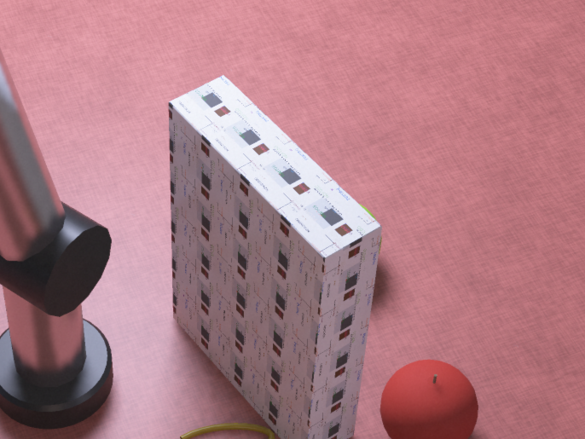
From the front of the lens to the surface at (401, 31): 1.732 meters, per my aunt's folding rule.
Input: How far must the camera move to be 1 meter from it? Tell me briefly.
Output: It works out to 0.732 meters.
